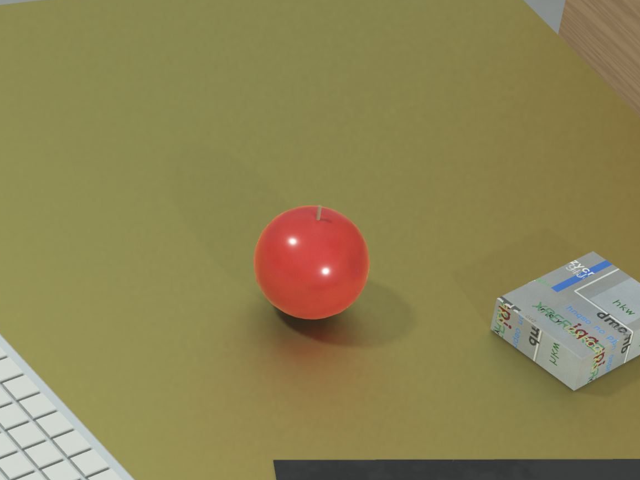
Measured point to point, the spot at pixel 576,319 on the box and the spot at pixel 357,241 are 15.1cm apart.
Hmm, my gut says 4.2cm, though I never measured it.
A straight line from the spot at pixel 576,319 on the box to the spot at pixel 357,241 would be 15.1cm long.
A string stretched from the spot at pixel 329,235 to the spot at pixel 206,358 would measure 11cm.
